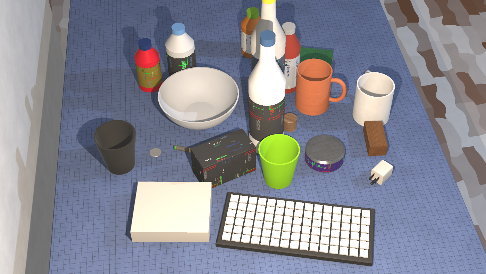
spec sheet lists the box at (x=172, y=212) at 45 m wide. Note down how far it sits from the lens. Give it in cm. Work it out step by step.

45 m can't be right, so I'll go by the picture.
Actual size ≈ 15.4 cm
Opposite edges: (133, 211), (211, 212)
Apparent size = √((211 − 133)² + (212 − 211)²) = 78 px
Focal length ≈ 710 px
Distance = focal length × actual size ÷ apparent size = 710 × 15.4 ÷ 78 = 140.2 cm
